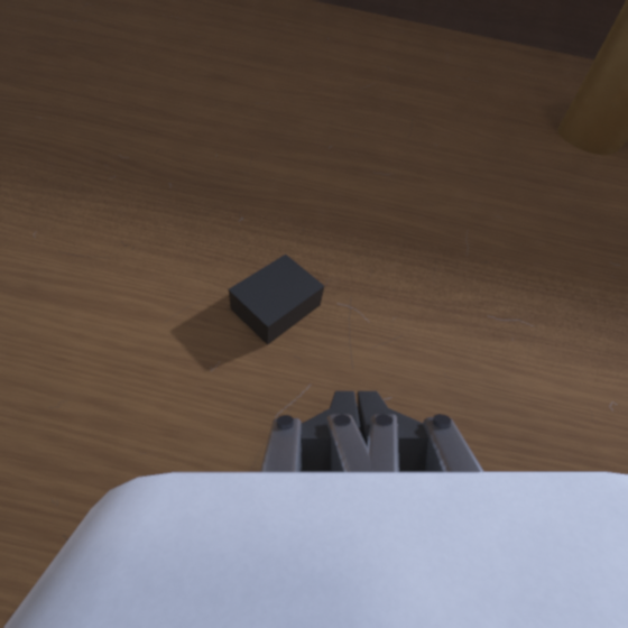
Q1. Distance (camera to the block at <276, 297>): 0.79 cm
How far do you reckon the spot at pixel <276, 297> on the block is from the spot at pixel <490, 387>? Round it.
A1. ~10 cm.

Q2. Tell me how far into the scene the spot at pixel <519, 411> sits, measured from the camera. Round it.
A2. ~15 cm.

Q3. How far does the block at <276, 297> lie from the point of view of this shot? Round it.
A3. That 0.79 cm doesn't fit this picture. I'd estimate 15 cm.

